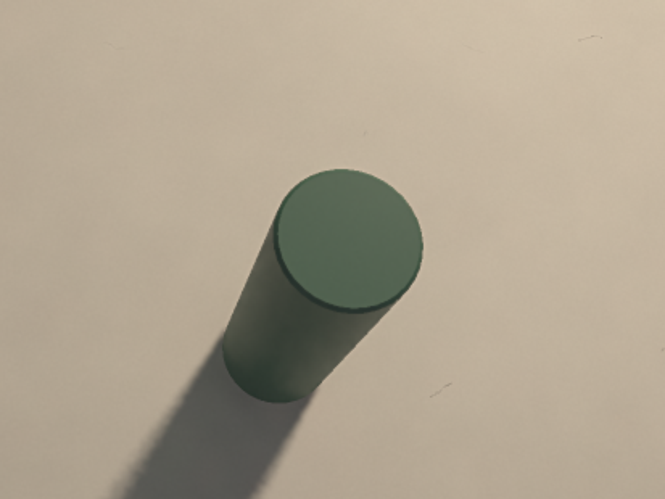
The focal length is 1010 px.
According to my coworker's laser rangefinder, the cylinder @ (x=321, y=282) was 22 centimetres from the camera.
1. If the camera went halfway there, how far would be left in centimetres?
11 centimetres.
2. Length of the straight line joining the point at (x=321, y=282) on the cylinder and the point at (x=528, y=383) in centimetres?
About 13.5 centimetres.
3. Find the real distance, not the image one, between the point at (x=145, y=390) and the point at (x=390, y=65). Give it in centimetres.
About 14.5 centimetres.
